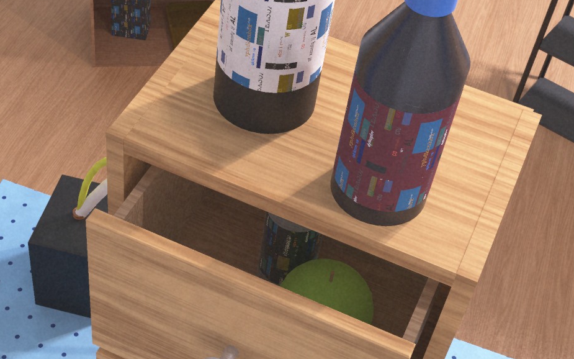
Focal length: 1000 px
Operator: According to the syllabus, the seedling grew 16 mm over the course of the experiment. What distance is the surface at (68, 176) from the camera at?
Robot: 1193 mm.
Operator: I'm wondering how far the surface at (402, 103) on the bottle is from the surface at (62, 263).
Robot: 653 mm.
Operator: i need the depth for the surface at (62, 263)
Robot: 1137 mm.
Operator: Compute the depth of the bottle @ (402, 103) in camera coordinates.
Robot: 588 mm.
